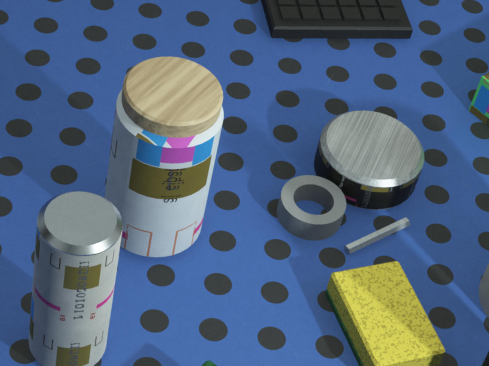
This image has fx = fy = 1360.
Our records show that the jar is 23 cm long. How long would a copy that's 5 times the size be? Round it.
115 cm
